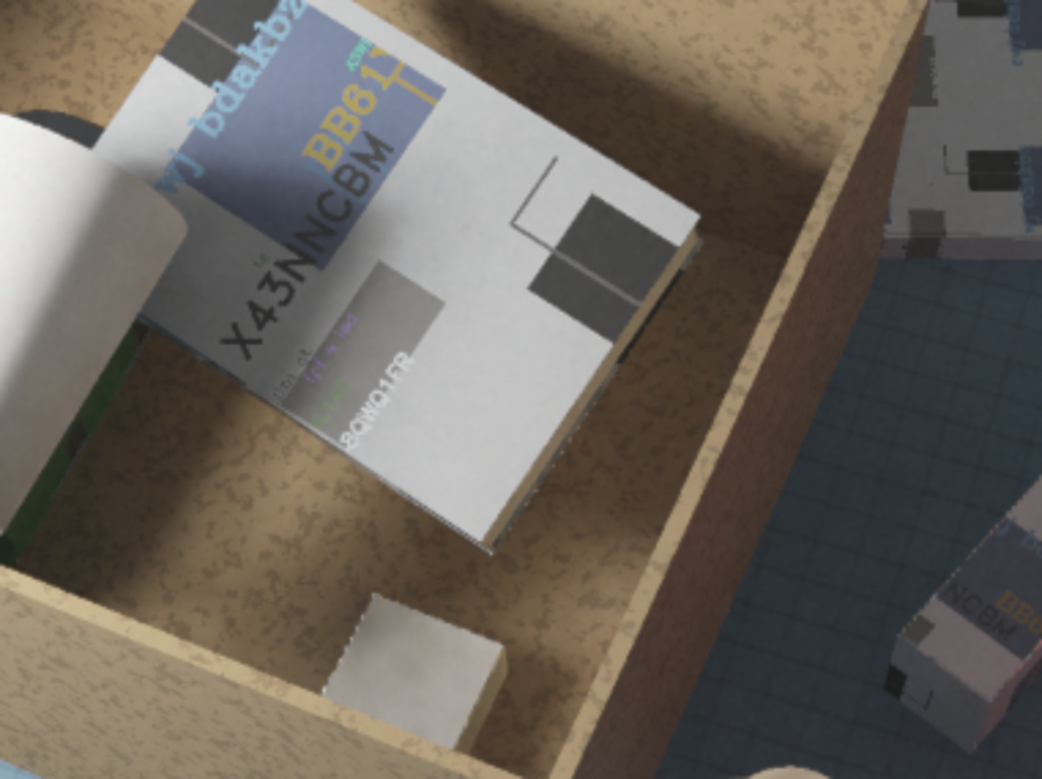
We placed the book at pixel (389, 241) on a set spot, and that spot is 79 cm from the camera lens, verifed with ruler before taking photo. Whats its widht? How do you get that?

Distance ≈ 79.0 cm (from the question)
Edge pixels: (263, 399), (474, 80)
Size in the image = √((474 - 263)² + (399 - 80)²) = 382 px
Focal length ≈ 2520 px
Actual size = distance × size in the image / focal length = 79.0 × 382 / 2520 = 12.0 cm
